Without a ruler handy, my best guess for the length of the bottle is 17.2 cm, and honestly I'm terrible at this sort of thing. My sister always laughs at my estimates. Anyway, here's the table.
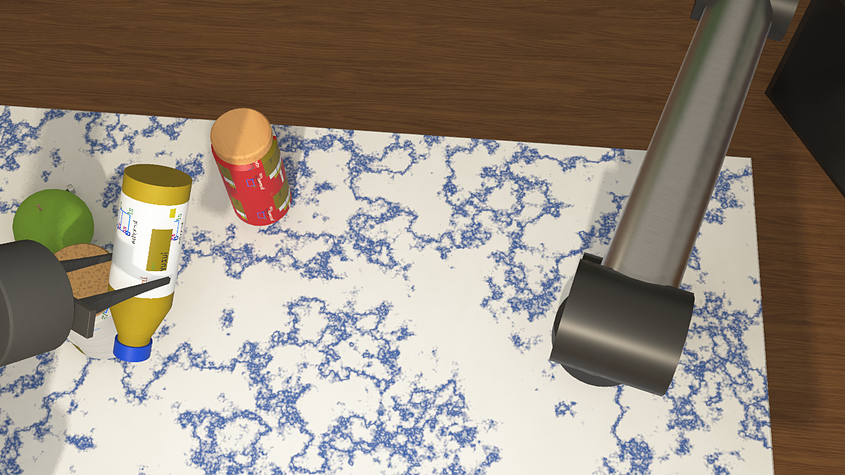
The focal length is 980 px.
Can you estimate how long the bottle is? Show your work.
Depth ≈ 78.1 cm
Endpoints: (129, 361), (160, 164)
Size in the image = √((160 - 129)² + (361 - 164)²) = 199 px
Physical size = depth × size in the image / focal length = 78.1 × 199 / 980 = 15.9 cm
